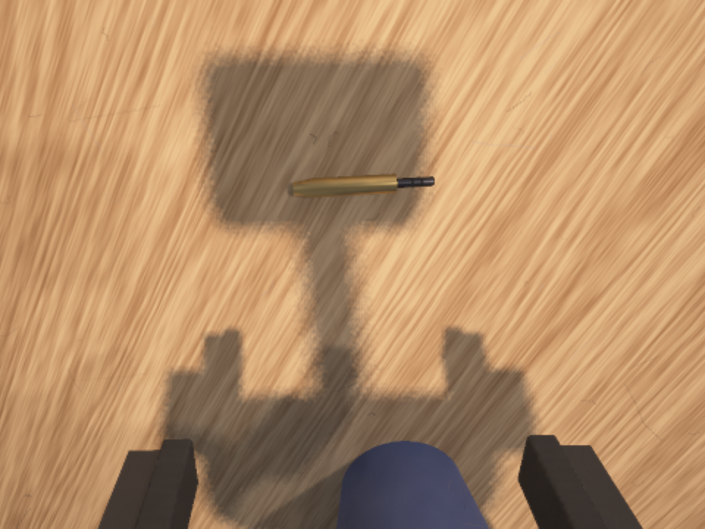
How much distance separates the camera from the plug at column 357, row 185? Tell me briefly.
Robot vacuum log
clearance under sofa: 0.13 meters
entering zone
Somewhere near 0.193 meters.
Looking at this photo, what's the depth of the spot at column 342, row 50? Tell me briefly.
0.181 meters or so.
